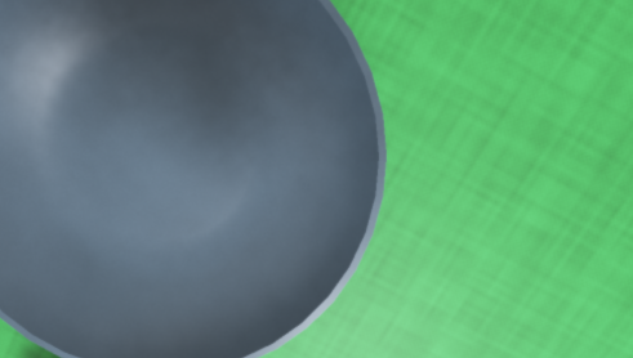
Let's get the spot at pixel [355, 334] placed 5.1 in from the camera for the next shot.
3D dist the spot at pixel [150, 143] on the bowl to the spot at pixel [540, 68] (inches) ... 6.9
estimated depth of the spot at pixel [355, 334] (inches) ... 9.3
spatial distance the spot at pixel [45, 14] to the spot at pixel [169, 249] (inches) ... 4.4
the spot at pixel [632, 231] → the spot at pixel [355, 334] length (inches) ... 5.5
